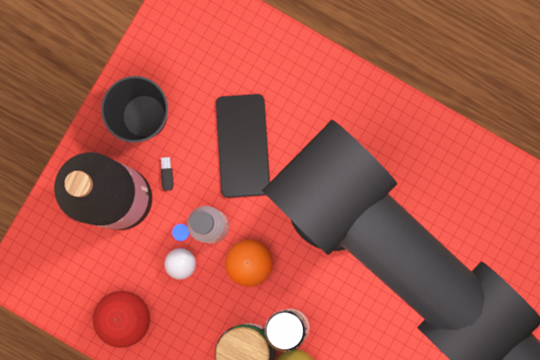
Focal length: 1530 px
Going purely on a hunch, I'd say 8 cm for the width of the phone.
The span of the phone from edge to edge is 7 cm.
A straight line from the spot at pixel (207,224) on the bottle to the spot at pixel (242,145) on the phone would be 17 cm long.
